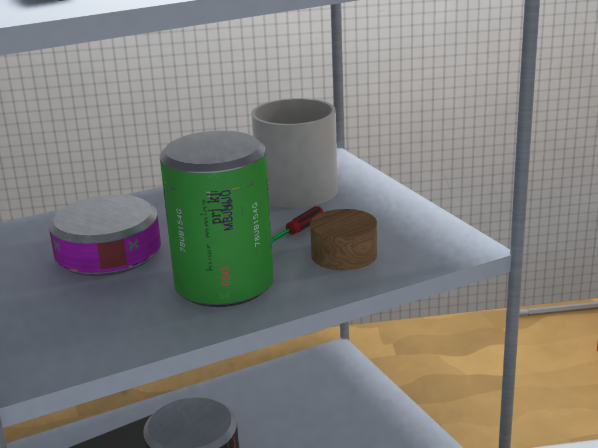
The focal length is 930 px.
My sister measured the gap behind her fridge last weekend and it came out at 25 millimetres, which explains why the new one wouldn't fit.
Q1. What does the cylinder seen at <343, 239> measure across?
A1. 50 millimetres

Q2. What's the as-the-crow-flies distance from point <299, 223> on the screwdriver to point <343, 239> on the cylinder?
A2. 78 millimetres

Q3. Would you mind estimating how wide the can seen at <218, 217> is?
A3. 72 millimetres

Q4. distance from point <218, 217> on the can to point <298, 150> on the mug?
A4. 181 millimetres

